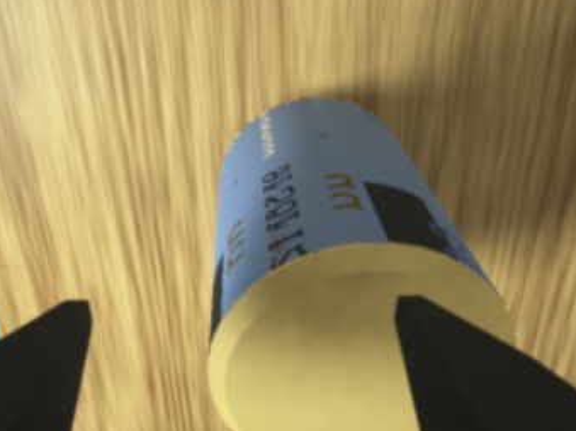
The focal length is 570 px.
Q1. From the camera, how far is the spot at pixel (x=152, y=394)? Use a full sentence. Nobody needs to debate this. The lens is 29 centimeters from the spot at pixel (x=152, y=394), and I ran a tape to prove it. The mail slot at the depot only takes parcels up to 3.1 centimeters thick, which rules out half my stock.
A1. In camera coordinates, the spot at pixel (x=152, y=394) has a depth of 29 centimeters.

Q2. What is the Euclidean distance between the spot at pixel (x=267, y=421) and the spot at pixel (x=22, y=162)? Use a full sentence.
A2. Measured point to point, the spot at pixel (x=267, y=421) and the spot at pixel (x=22, y=162) are 14.8 centimeters apart.

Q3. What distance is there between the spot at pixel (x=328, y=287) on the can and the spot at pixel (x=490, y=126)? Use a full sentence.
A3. Going straight from the spot at pixel (x=328, y=287) on the can to the spot at pixel (x=490, y=126) covers 13.7 centimeters.

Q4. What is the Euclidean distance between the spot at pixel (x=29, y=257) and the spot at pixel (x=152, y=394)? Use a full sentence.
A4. The Euclidean distance from the spot at pixel (x=29, y=257) to the spot at pixel (x=152, y=394) measures 9.7 centimeters.

